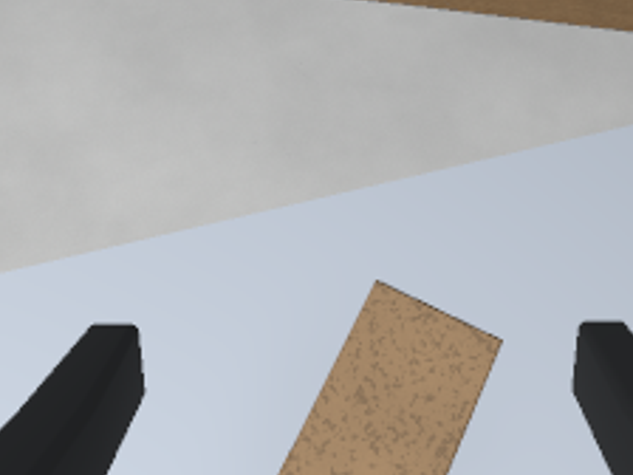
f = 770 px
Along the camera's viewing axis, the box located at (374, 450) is 182 mm out.
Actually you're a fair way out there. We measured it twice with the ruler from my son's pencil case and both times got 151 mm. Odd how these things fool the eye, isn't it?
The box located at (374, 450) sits 151 mm from the camera.
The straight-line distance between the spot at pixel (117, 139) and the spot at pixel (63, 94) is 26 mm.
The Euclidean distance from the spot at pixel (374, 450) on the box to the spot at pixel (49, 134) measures 168 mm.
